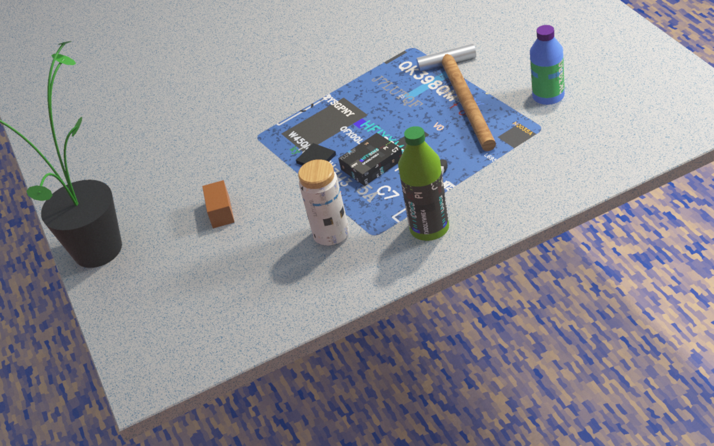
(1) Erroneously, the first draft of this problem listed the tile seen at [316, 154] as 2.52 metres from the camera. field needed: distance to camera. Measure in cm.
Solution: about 188 cm
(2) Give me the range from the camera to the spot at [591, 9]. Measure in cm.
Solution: about 208 cm
